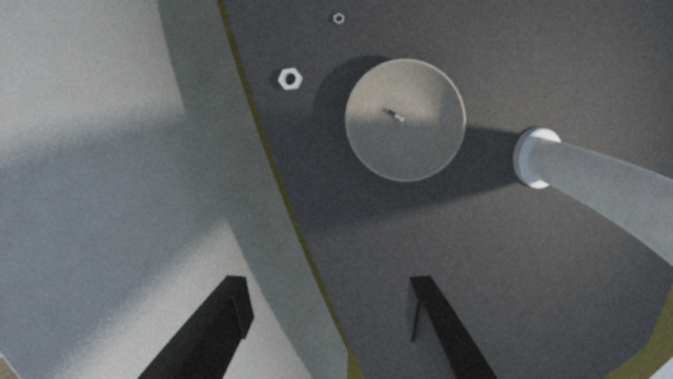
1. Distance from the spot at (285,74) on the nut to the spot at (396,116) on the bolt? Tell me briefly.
Just about 15cm.
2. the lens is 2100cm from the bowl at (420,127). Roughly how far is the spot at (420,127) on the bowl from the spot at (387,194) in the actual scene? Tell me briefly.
About 10cm, straight-line.
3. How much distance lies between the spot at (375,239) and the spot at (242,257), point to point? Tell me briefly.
Approximately 36.2cm.
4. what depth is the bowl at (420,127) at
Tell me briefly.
About 35.9cm, going by the photo. Is 2100cm a typo?
